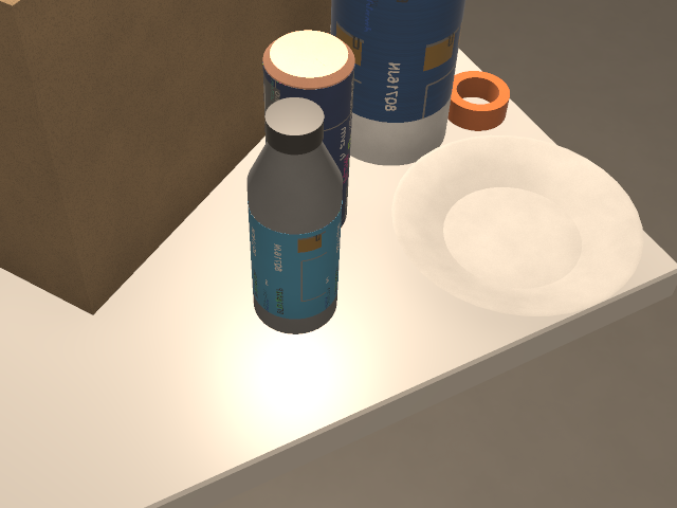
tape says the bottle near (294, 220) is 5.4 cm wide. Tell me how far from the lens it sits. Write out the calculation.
Real size ≈ 5.4 cm (your figure)
Edges: (249, 215), (341, 215)
Size in pixels = 341 - 249 = 92 px
Focal length ≈ 950 px
Depth = focal length * real size / size in pixels = 950 * 5.4 / 92 = 55.8 cm
